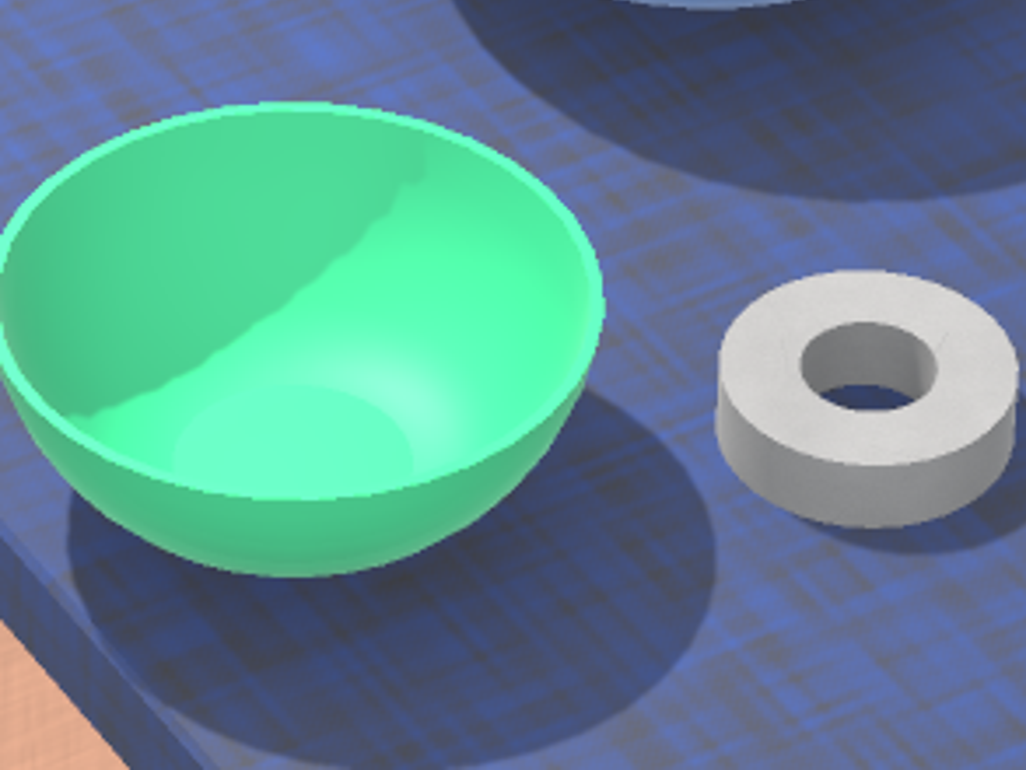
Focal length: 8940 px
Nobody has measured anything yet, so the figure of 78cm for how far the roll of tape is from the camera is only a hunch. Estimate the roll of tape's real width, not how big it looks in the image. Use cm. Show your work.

Depth: about 205.6 cm
Edges: (718, 391), (1015, 407)
Span in the image = sqrt((1015 - 718)^2 + (407 - 391)^2) = 297 px
Actual span = depth * span in the image / focal length = 205.6 * 297 / 8940 = 6.8 cm
